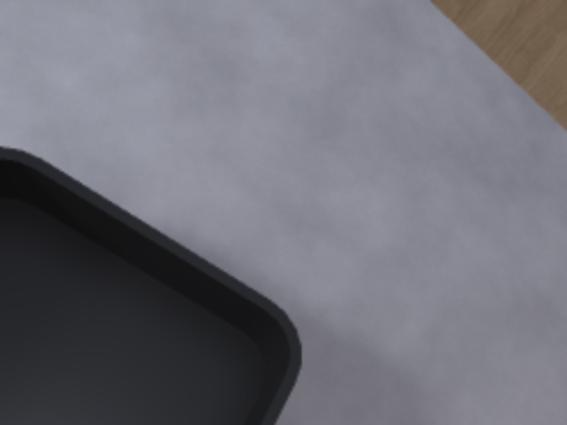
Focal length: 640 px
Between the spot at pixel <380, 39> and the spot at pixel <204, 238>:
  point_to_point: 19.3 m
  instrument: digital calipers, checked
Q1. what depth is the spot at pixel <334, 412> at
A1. Approximately 30.2 cm.

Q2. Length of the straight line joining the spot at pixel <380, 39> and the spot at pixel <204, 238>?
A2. About 19.3 cm, going by the photo. Is 19.3 m a typo?

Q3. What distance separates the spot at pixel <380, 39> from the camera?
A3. Approximately 42.3 cm.

